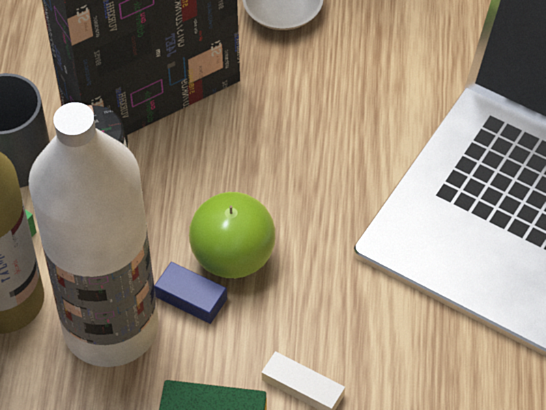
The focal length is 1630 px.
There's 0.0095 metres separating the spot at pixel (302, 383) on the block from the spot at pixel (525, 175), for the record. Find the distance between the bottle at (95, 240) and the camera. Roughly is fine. It's 1.3 metres away.
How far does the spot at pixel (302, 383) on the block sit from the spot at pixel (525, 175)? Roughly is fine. Roughly 0.3 metres. The 0.0095 metres figure must have the wrong number or unit.
